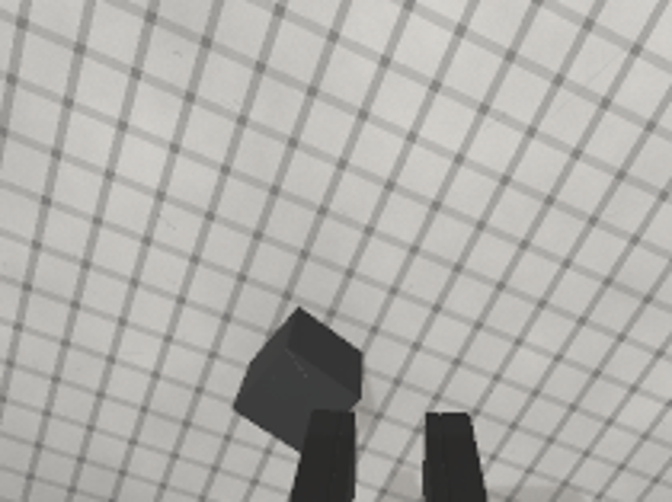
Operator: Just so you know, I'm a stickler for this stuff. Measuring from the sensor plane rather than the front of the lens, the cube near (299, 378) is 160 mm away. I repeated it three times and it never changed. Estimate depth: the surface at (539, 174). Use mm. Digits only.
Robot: 163
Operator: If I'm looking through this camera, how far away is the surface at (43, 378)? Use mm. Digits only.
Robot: 198
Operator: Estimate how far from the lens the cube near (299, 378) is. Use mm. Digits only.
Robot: 160
